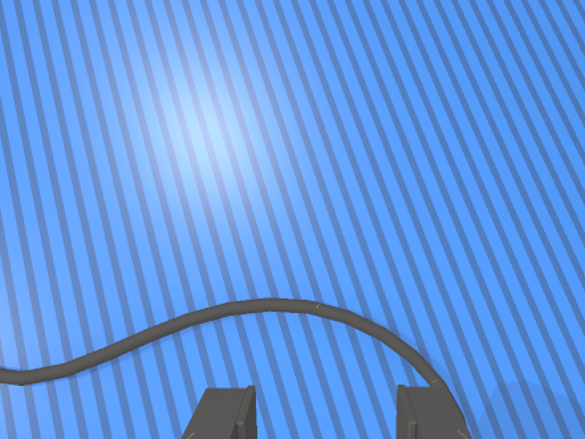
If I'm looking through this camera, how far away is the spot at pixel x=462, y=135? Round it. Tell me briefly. The spot at pixel x=462, y=135 sits about 23 cm away.
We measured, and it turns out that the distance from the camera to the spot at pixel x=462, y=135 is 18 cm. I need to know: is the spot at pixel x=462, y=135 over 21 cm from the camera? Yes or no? no
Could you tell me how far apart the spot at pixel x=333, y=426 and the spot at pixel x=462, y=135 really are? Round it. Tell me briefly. It comes to 12 cm.
